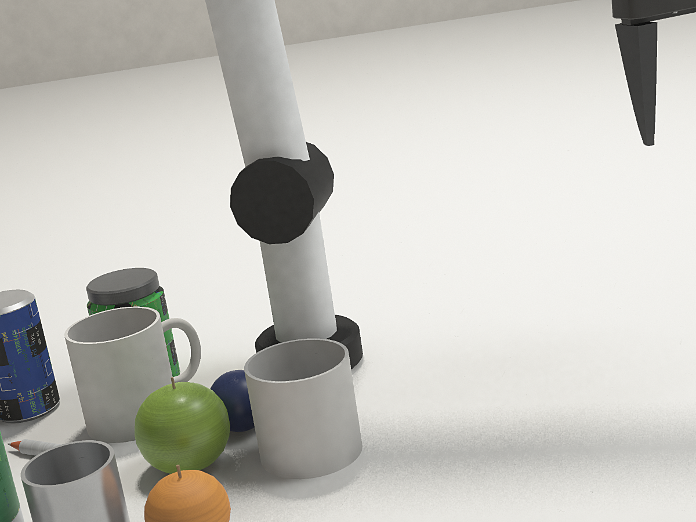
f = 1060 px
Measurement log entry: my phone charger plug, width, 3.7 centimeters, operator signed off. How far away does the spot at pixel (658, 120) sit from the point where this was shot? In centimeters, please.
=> 193.7
